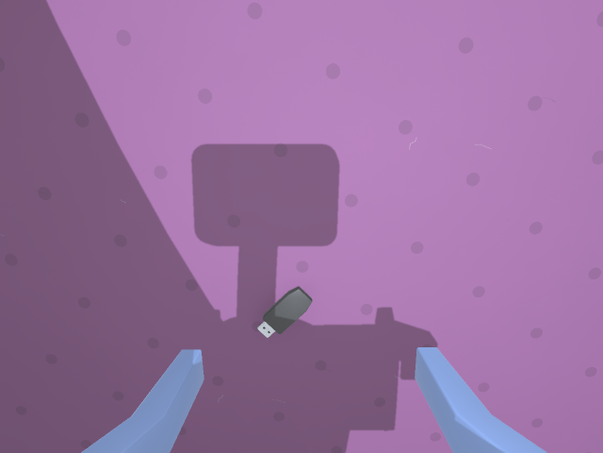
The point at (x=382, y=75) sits 5.5 in from the camera.
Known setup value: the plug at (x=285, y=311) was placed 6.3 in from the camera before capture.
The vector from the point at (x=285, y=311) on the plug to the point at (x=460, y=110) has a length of 5.2 in.
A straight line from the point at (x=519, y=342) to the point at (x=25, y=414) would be 11.6 in long.
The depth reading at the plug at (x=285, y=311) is 6.3 in.
